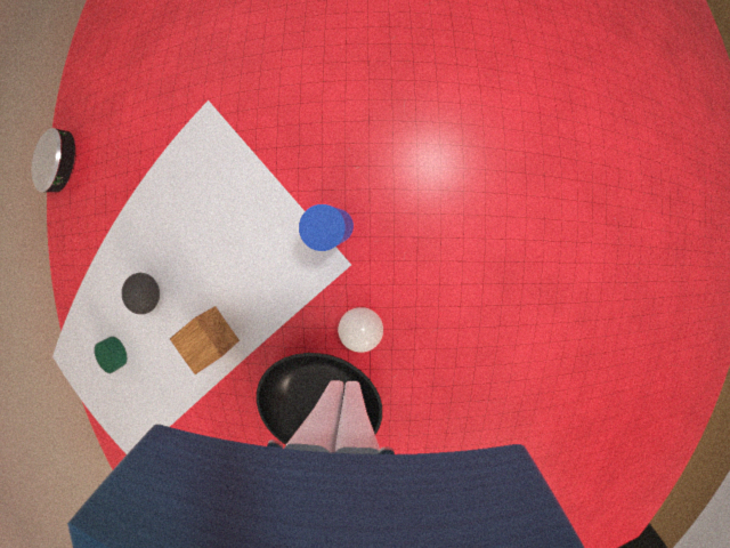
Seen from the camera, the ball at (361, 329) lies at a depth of 0.238 m.
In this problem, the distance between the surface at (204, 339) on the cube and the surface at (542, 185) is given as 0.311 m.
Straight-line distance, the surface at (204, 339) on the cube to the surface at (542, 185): 0.311 m.
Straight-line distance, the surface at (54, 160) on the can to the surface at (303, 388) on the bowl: 0.384 m.
